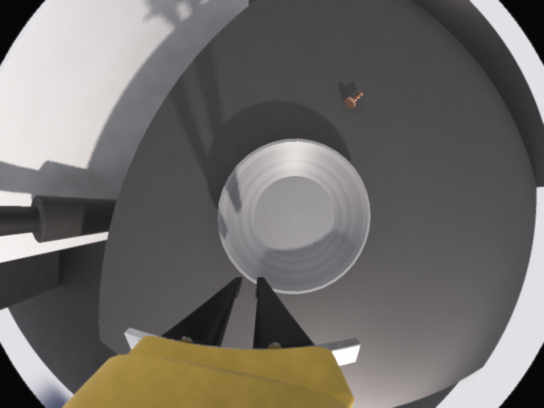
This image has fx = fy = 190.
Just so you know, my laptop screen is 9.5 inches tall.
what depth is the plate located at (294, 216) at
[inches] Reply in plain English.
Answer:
Depth: 7.5 inches.
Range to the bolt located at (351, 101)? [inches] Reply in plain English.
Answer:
Roughly 7.4 inches.
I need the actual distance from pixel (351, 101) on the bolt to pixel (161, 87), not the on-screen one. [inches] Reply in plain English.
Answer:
The distance is about 23.8 inches.
